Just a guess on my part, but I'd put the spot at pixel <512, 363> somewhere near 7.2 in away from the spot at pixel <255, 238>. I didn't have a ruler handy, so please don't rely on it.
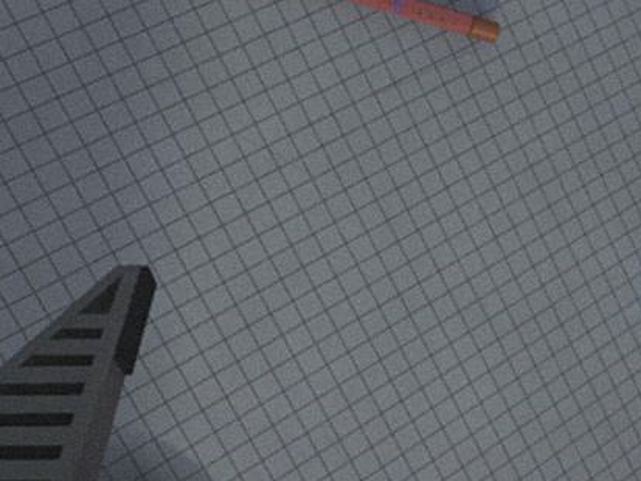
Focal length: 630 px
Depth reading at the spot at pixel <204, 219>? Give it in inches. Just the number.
10.7
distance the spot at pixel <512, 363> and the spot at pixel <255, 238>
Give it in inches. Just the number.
5.3
